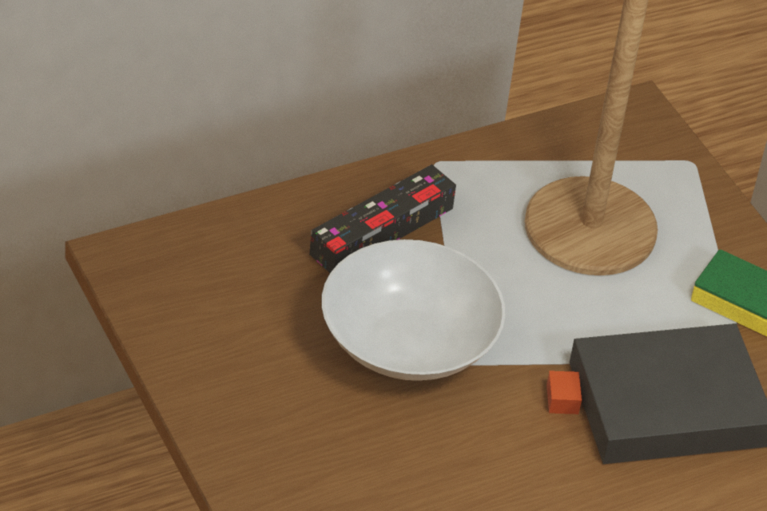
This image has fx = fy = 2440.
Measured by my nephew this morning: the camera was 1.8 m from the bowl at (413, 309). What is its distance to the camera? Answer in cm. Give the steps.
Depth: about 180.0 cm, as given
There's nothing to calculate: the depth is 180.0 cm.
